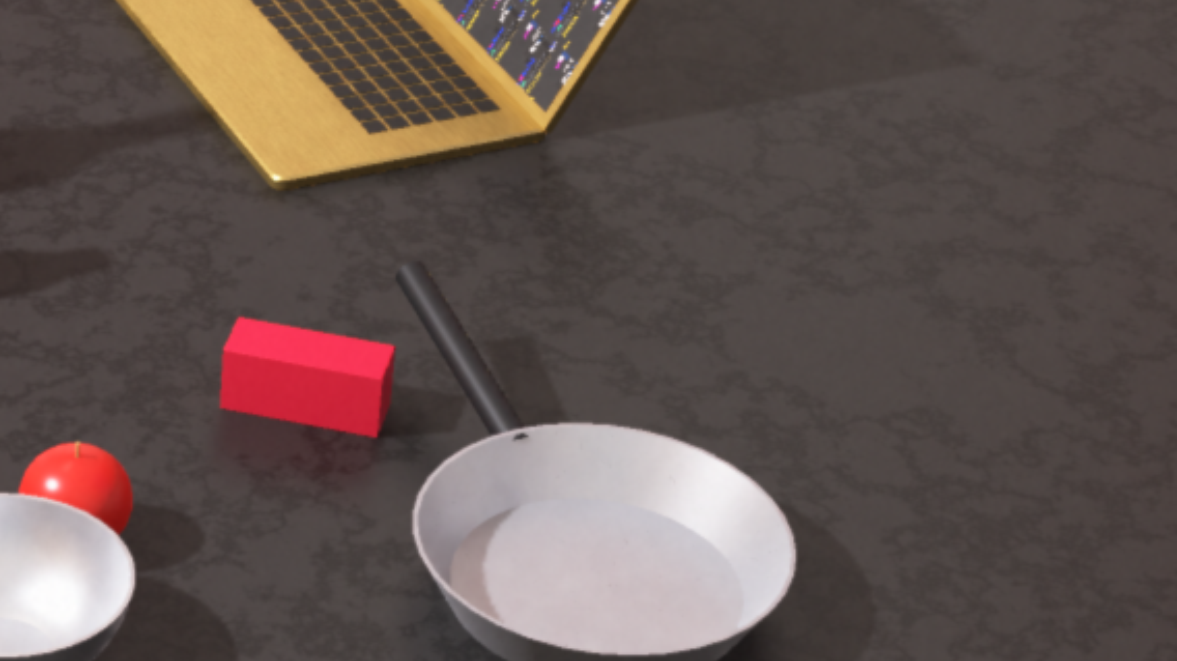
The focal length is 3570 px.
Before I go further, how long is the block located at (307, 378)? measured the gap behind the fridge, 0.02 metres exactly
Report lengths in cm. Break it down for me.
Depth: about 237.4 cm
Edges: (224, 361), (391, 393)
Apparent size = sqrt((391 - 224)^2 + (393 - 361)^2) = 170 px
True size = depth * apparent size / focal length = 237.4 * 170 / 3570 = 11.3 cm
